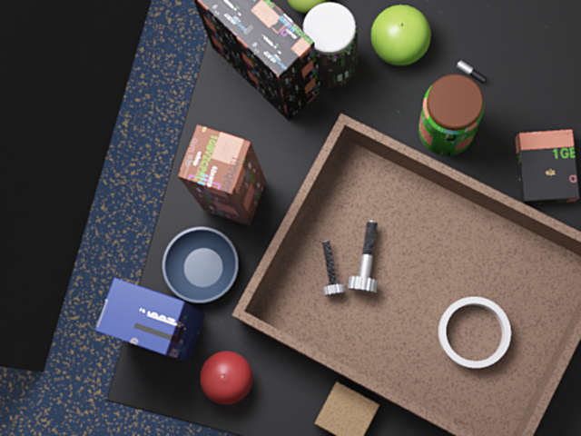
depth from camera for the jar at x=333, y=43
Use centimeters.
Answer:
about 131 cm
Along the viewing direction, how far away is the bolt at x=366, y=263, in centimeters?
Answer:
about 138 cm
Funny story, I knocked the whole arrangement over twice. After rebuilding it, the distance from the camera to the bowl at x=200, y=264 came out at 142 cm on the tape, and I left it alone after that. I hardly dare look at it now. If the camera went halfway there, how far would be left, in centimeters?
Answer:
71 cm
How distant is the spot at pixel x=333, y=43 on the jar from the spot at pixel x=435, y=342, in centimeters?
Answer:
about 42 cm
